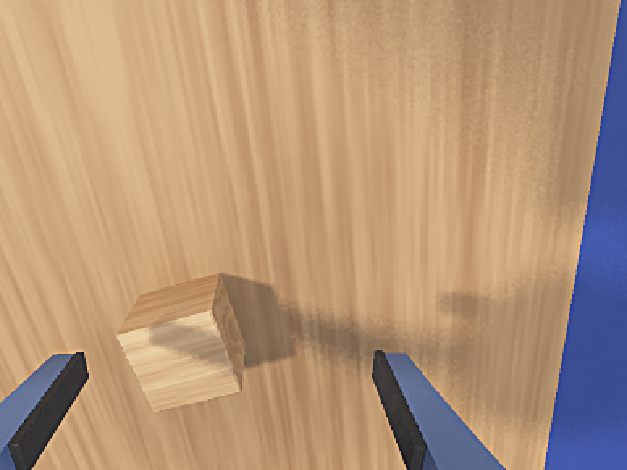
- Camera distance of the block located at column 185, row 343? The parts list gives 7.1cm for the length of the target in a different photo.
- About 13cm from the camera.
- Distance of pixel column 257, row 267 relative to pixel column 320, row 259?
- The distance is about 2.3cm.
